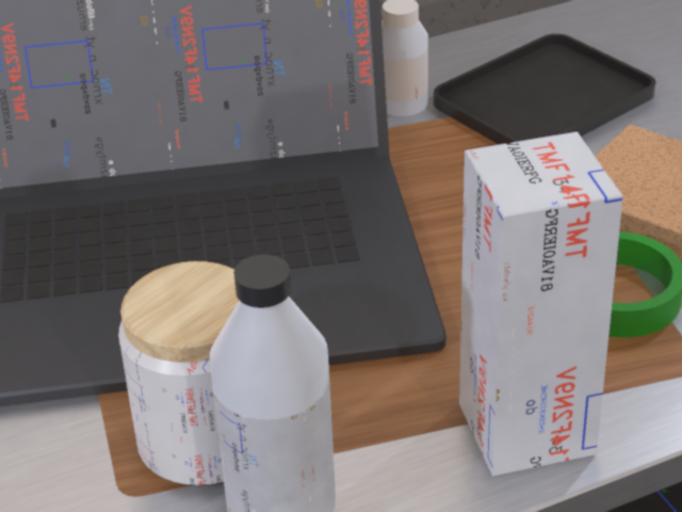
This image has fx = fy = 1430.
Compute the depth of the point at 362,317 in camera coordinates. about 101 cm
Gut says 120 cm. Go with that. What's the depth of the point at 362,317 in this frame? about 101 cm
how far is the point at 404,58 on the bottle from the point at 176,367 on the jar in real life about 46.2 cm
